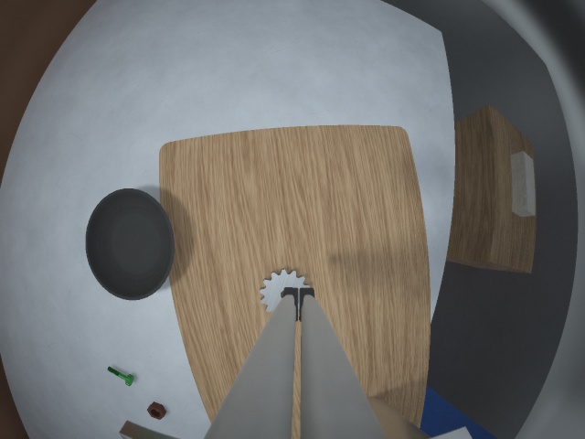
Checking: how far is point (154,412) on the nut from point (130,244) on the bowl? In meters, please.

Point (154,412) on the nut and point (130,244) on the bowl are 0.201m apart.

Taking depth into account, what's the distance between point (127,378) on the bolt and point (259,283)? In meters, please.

A straight line from point (127,378) on the bolt to point (259,283) would be 0.19m long.

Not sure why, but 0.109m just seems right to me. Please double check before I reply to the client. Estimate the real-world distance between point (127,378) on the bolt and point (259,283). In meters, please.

Straight-line distance, point (127,378) on the bolt to point (259,283): 0.19m.

